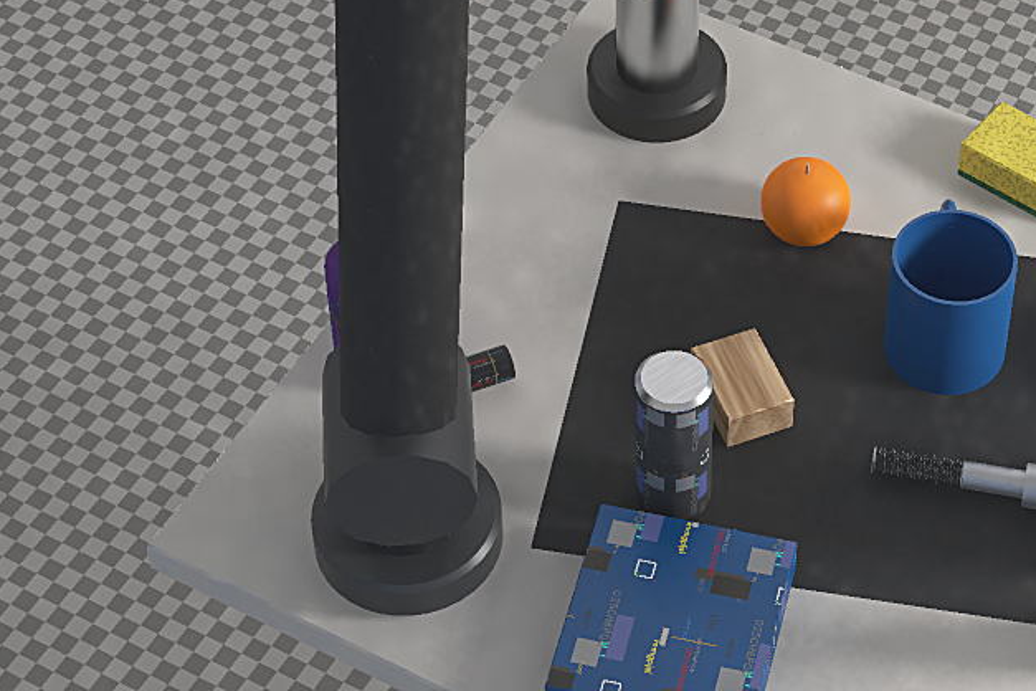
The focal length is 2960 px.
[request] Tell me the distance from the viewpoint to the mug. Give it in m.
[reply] 2.09
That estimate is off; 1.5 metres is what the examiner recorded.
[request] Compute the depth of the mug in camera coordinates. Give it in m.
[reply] 1.5
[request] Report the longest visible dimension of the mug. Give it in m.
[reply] 0.1
